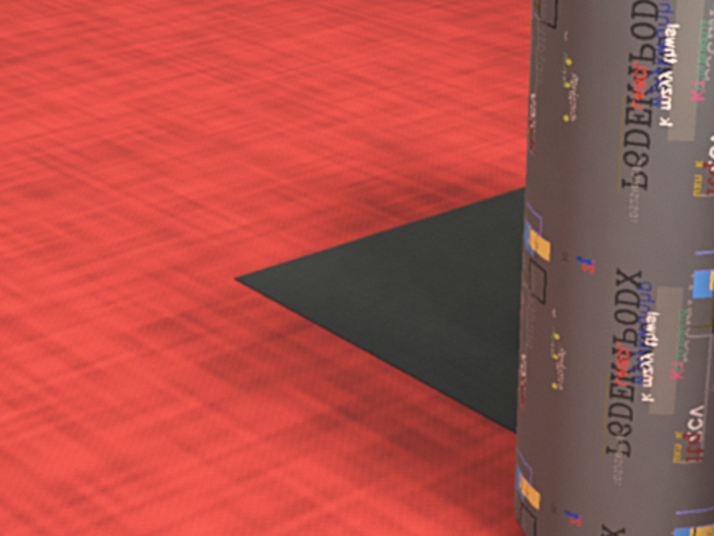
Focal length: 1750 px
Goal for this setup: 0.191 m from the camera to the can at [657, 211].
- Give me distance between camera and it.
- The z-distance from the camera to the can at [657, 211] is 0.306 m.
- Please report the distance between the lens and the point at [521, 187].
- The distance between the lens and the point at [521, 187] is 0.543 m.
